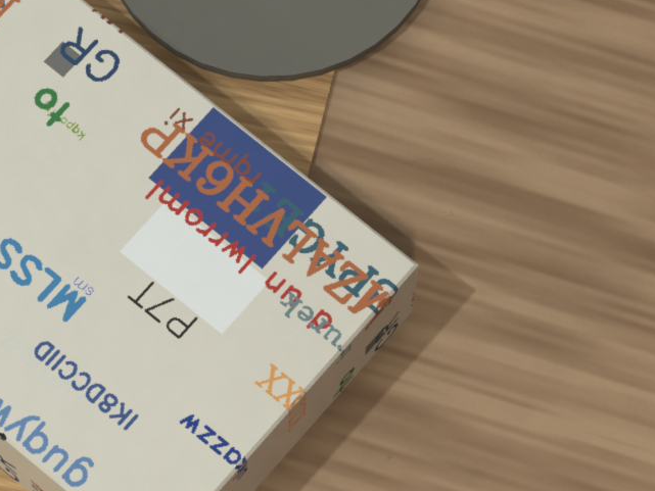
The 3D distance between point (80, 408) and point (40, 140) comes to 7 cm.
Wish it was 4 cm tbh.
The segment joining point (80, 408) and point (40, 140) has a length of 7 cm.
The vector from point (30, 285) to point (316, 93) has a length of 10 cm.
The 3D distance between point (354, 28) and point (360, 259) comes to 8 cm.
